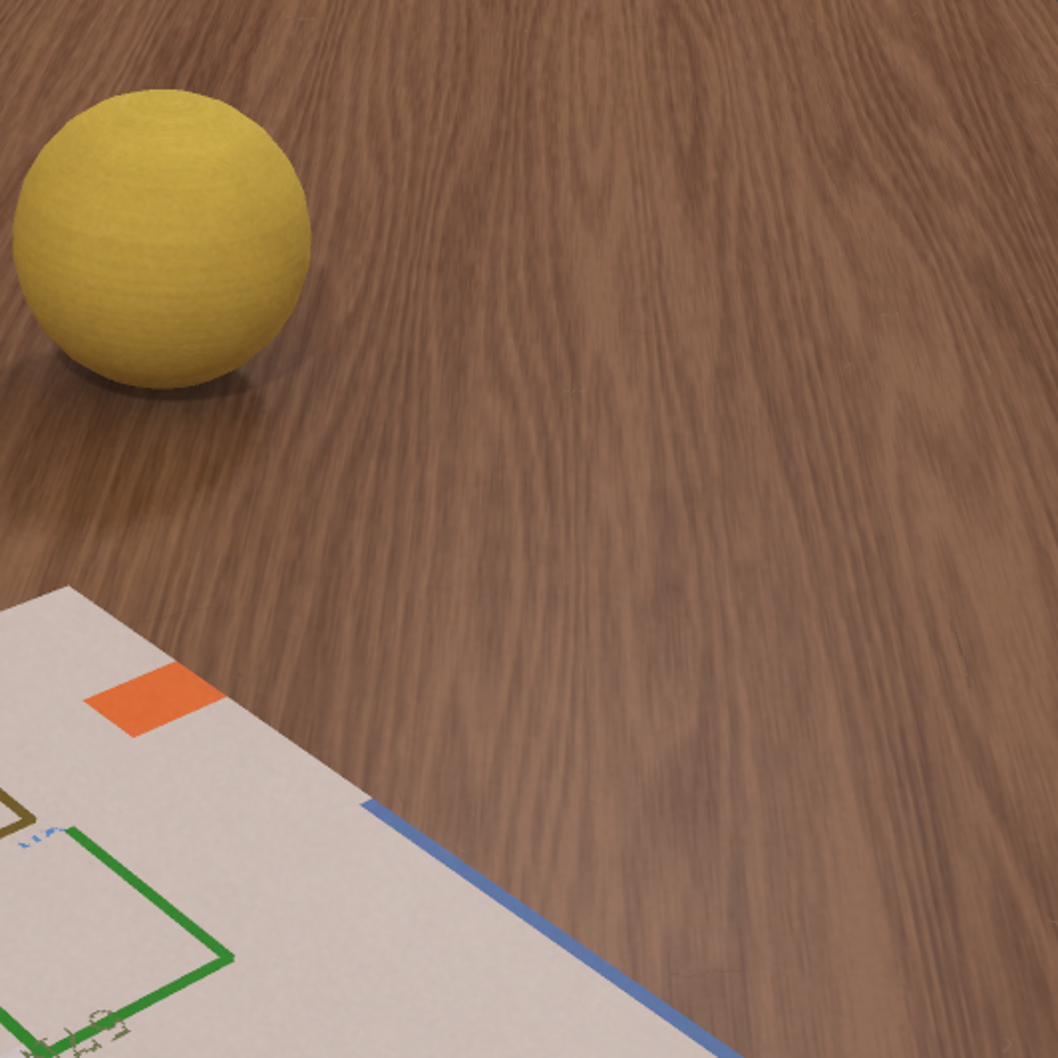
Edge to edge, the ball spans 4 centimetres.
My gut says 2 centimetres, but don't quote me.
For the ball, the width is 4 centimetres.
